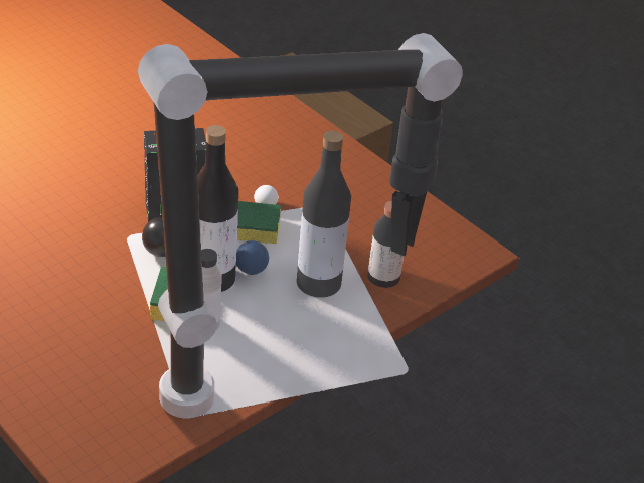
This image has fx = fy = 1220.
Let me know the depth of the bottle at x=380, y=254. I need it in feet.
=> About 6.6ft
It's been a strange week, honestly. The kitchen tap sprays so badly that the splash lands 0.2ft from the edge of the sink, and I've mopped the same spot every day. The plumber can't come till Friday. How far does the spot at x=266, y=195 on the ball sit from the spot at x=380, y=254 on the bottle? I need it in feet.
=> About 0.9ft
